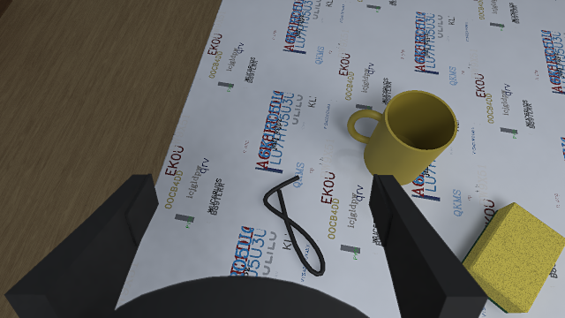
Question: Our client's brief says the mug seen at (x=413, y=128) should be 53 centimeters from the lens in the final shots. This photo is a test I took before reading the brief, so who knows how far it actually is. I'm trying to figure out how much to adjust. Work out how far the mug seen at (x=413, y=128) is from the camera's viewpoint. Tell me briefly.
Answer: Estimated at 48.3 centimeters.

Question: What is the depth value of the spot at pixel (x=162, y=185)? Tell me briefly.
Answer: Maybe 47.4 centimeters.

